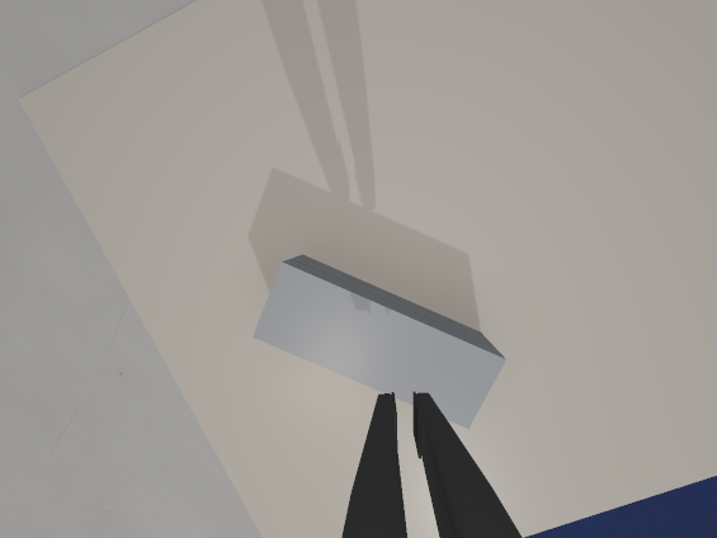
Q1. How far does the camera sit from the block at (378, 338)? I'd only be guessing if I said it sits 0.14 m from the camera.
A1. Close to 0.156 m.

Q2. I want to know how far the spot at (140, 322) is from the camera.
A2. Depth: 0.21 m.

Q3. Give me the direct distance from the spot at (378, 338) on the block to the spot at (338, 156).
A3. It comes to 0.104 m.

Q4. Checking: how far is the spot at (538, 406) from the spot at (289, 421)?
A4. That's roughly 0.16 m.

